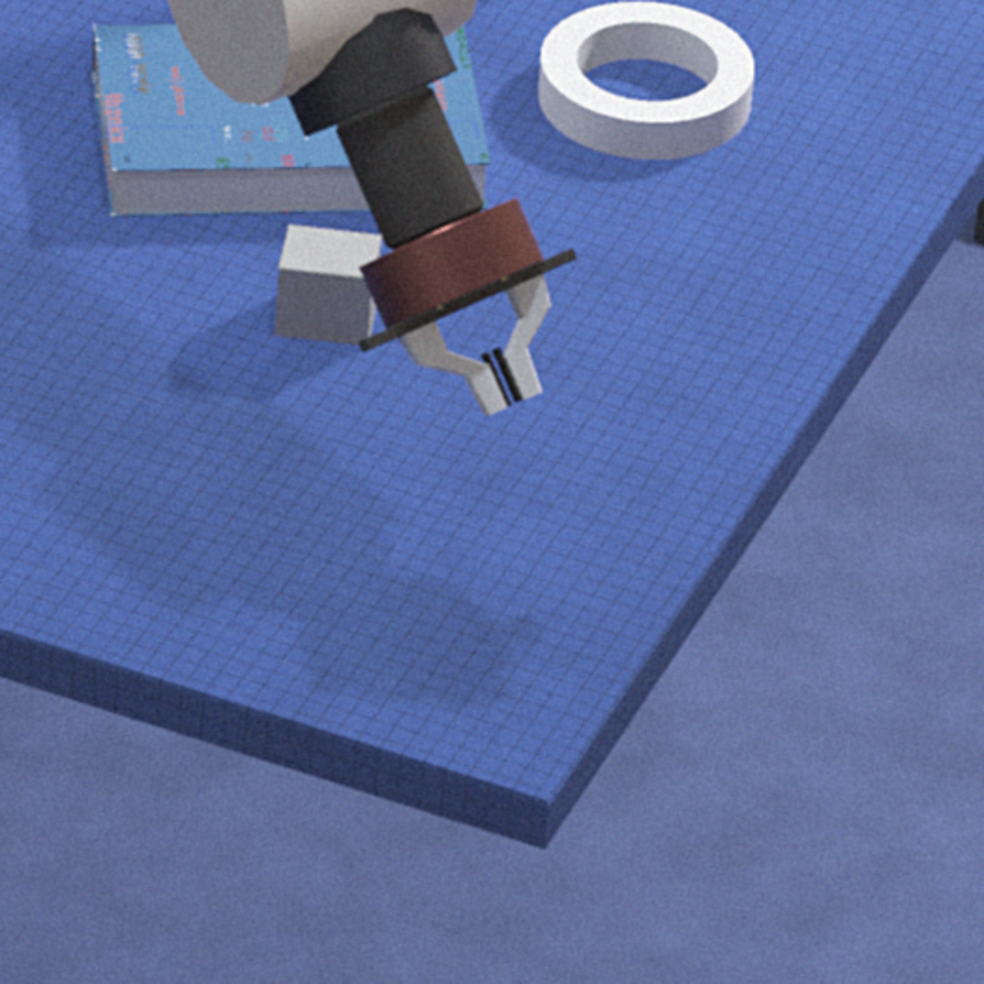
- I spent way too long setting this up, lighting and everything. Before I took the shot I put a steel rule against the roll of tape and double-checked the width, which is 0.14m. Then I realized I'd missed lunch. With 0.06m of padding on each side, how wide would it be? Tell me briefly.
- That would be 0.26m.
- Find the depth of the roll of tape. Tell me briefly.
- Depth: 5.18m.
